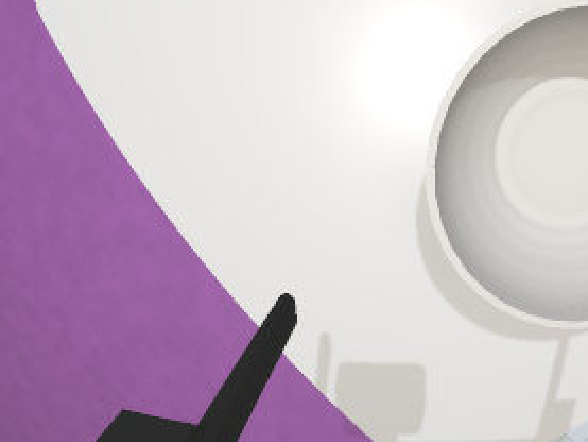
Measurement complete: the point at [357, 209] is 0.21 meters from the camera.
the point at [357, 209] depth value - 0.21 meters
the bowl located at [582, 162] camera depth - 0.17 meters
